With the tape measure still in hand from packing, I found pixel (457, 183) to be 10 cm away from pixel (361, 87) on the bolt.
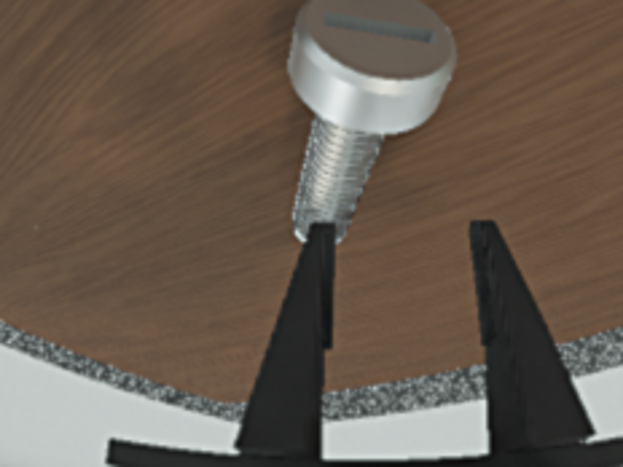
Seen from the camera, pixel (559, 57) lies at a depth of 13.7 cm.
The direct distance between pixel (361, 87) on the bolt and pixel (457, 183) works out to 10 cm.
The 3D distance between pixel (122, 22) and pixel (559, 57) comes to 12.3 cm.
